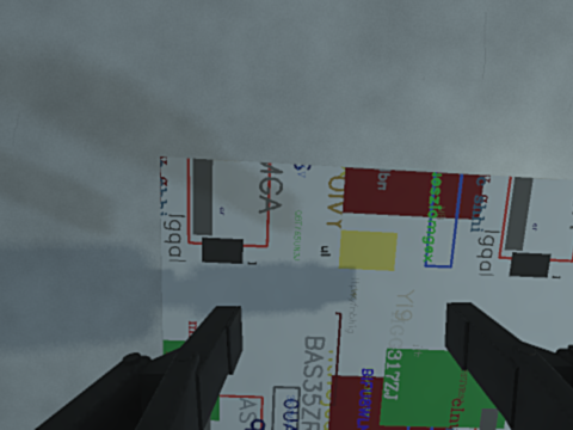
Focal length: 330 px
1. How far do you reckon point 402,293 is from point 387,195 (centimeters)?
approximately 6 cm
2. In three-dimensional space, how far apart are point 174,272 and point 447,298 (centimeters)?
approximately 16.2 cm
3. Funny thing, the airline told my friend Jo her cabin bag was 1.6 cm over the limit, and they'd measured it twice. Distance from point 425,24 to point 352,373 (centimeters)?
approximately 20.5 cm
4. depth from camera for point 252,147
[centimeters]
approximately 18.5 cm
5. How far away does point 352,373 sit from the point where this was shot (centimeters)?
approximately 20 cm
